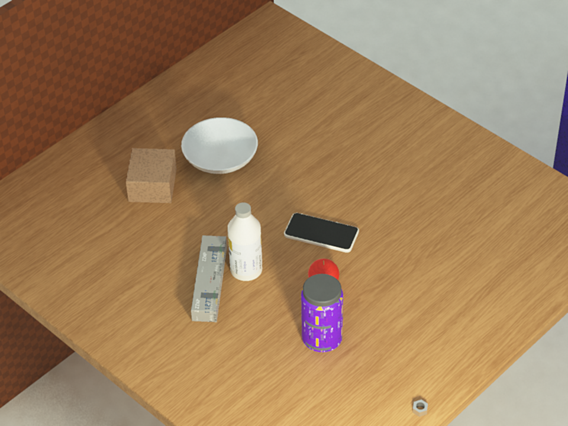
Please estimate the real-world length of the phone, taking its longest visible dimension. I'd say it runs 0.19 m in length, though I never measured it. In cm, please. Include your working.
Distance from the camera ≈ 309.5 cm
Edge pixels: (288, 224), (355, 240)
Size in the image = √((355 - 288)² + (240 - 224)²) = 69 px
Focal length ≈ 1520 px
Physical size = distance from the camera · size in the image / focal length = 309.5 · 69 / 1520 = 14.0 cm
